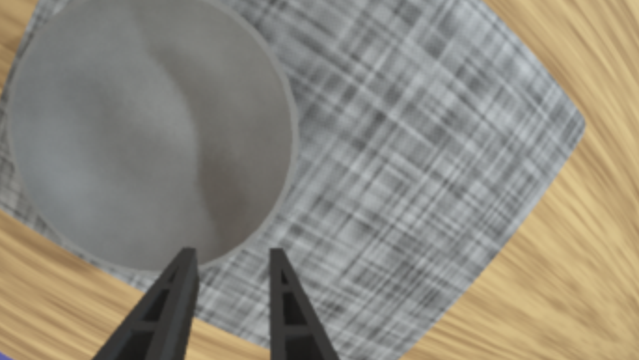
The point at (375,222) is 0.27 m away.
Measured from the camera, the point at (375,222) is 0.27 m away.
